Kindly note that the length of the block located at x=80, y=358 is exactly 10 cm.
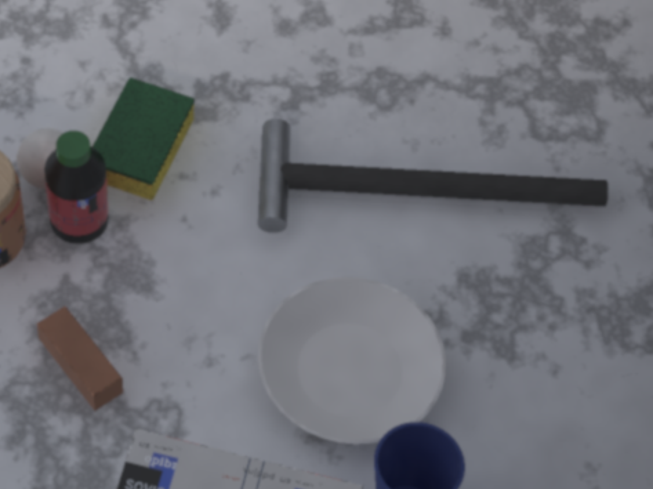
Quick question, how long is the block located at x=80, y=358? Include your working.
Actual size = 10.0 cm (given)
Answer: 10.0 cm
